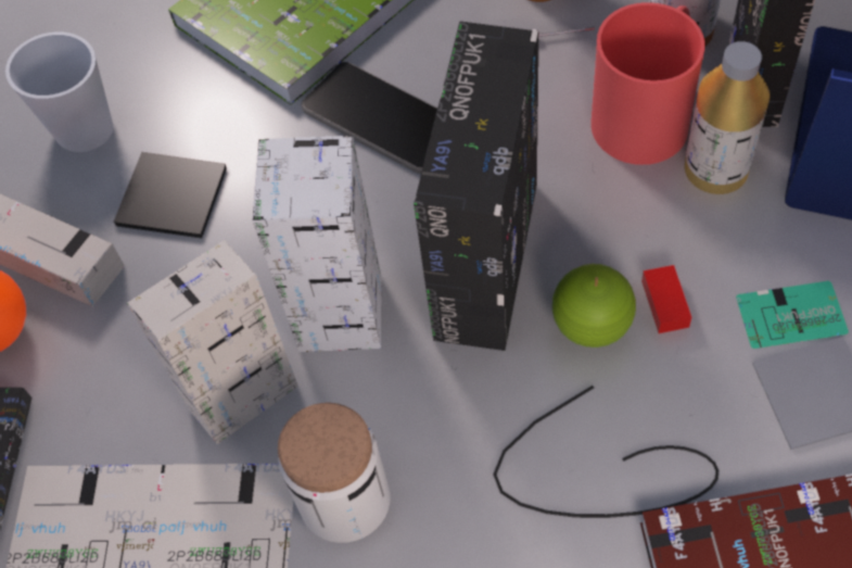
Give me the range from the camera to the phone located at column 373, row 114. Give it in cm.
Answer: 107.3 centimetres or so.
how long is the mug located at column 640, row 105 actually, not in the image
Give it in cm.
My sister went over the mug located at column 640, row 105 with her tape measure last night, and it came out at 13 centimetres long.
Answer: It's 13 centimetres long.
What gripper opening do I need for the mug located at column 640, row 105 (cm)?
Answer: 8.1 centimetres wide.
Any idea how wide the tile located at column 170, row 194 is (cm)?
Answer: 7.4 centimetres
